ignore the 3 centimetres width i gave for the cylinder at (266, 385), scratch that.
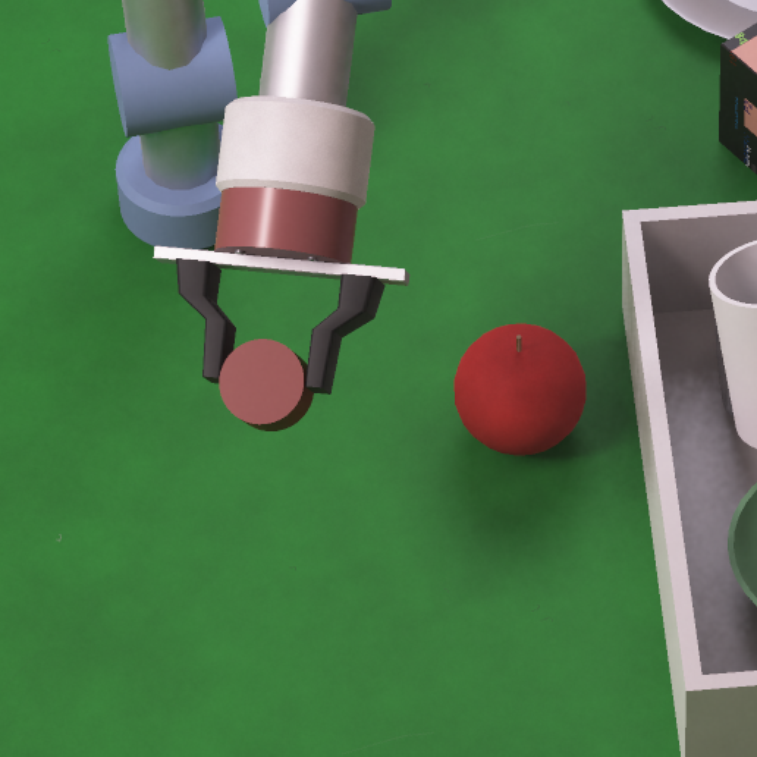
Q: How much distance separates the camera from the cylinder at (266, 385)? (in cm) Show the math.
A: Physical size: about 4.4 cm
Opposite edges: (233, 352), (300, 419)
Apparent size = sqrt((300 - 233)^2 + (419 - 352)^2) = 95 px
Focal length: about 4730 px
Depth = focal length * physical size / apparent size = 4730 * 4.4 / 95 = 219.1 cm
